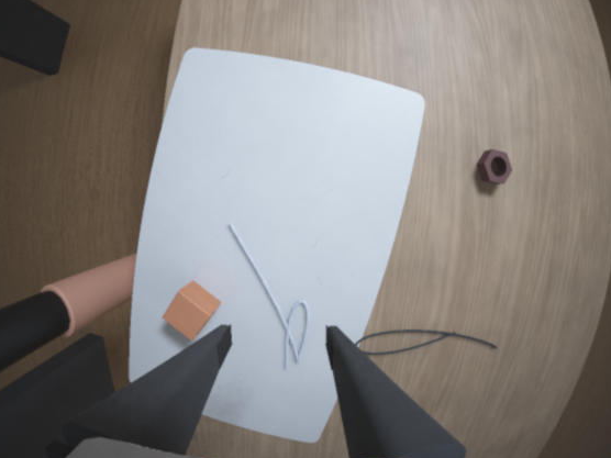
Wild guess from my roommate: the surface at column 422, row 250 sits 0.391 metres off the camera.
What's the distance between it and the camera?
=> About 0.34 metres.
